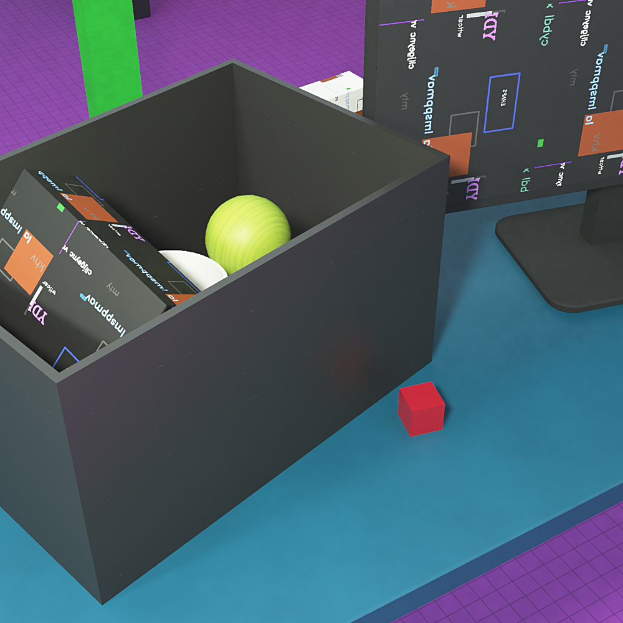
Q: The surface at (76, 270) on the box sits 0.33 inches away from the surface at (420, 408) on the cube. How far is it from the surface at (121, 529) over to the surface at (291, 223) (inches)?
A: ~15.3 inches
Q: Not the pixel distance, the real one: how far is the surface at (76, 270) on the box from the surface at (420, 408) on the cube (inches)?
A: I think there's been a mix-up: it looks like 12.6 inches, not 0.33 inches.
